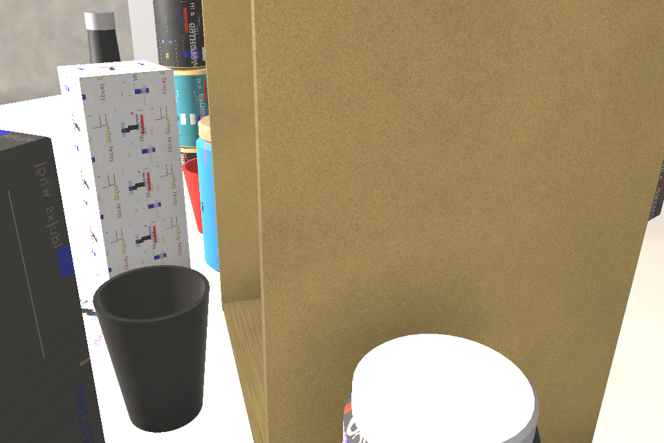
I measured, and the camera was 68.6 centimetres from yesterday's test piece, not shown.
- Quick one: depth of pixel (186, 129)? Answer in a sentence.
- That's 83 centimetres.
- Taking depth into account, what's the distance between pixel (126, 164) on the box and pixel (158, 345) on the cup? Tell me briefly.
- Roughly 21.3 centimetres in a straight line.
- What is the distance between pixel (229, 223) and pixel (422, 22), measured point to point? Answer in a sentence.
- It's about 29 centimetres.
